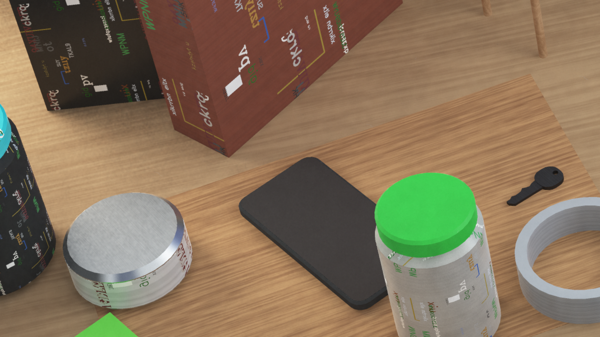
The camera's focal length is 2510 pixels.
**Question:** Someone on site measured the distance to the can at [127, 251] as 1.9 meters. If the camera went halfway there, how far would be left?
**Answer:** 0.95 meters

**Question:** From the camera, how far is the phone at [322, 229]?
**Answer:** approx. 1.92 meters

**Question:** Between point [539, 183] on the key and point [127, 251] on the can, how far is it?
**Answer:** approx. 0.32 meters

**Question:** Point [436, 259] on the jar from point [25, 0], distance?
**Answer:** approx. 0.46 meters

